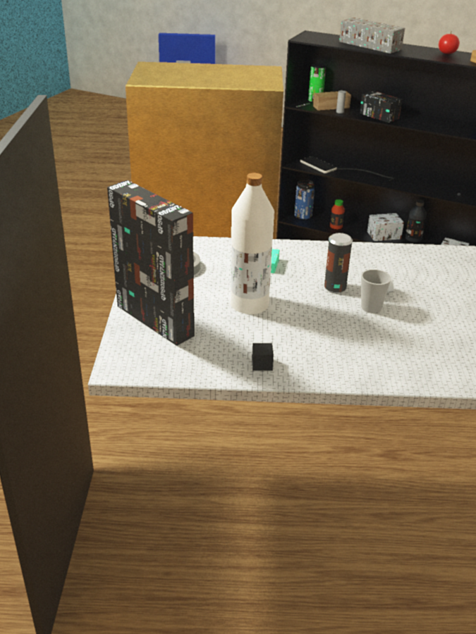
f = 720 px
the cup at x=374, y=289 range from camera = 158 centimeters
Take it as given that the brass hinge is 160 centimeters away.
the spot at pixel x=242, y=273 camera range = 155 centimeters
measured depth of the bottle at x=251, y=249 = 151 centimeters
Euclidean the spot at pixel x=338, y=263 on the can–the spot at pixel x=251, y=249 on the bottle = 23 centimeters
